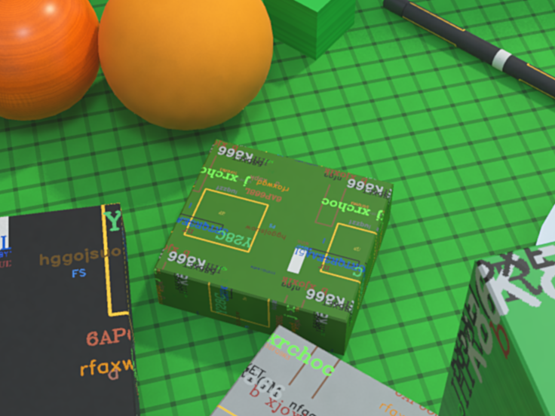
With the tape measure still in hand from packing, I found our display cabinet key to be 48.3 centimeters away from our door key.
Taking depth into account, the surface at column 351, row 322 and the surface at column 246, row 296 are 4.6 centimeters apart.
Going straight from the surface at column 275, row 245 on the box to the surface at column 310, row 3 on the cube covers 14.6 centimeters.
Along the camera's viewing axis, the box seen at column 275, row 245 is 48.4 centimeters out.
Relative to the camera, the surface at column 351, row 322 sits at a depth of 47.6 centimeters.
